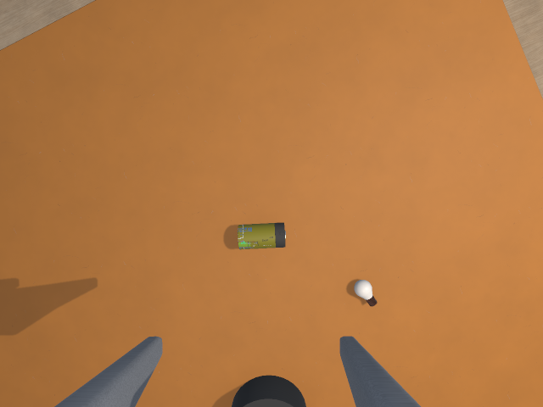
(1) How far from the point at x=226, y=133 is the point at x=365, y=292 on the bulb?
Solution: The distance is about 281 mm.
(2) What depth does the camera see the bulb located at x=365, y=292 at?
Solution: About 413 mm from the camera.
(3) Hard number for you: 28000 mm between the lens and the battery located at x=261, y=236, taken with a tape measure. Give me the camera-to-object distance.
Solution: About 398 mm, going by the photo. Is 28000 mm a typo?
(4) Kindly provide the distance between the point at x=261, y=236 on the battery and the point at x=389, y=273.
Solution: Approximately 189 mm.
